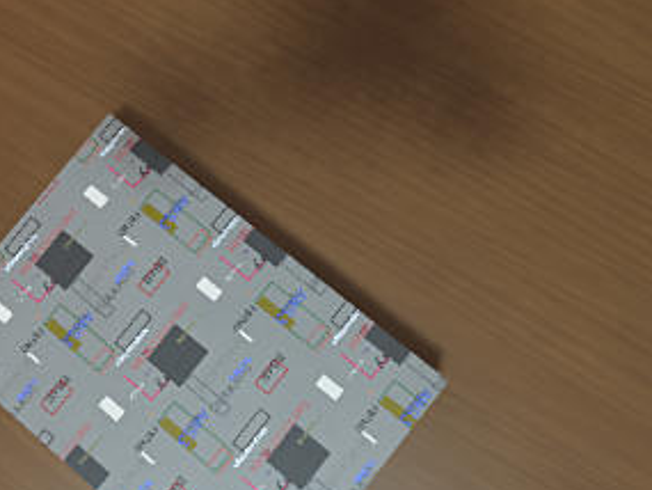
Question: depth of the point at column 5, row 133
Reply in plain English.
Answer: Relative to the camera, the point at column 5, row 133 sits at a depth of 424 millimetres.

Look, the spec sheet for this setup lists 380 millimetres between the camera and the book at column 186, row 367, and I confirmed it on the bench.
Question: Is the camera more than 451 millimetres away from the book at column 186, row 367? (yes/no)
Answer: no

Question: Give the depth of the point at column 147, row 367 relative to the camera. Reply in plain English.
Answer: The camera is separated from the point at column 147, row 367 by 379 millimetres.

